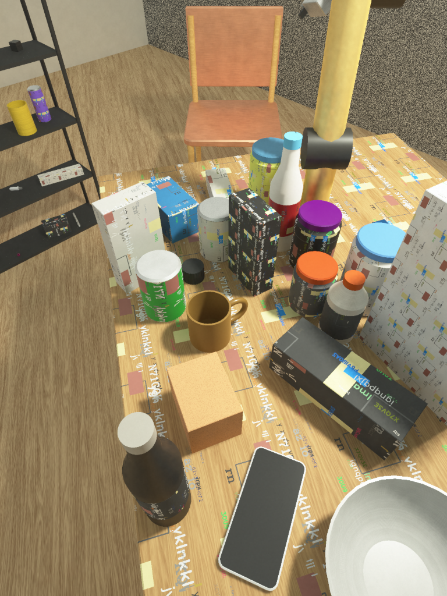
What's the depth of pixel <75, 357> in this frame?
It's roughly 152cm from the lens.

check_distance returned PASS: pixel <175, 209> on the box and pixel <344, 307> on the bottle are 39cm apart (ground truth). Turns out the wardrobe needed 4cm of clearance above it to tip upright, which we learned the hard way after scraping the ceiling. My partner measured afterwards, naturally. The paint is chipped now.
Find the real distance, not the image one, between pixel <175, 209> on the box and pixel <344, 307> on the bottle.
The answer is 39cm.

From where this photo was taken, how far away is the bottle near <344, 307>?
58cm.

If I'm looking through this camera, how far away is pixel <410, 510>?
The camera is 46cm from pixel <410, 510>.

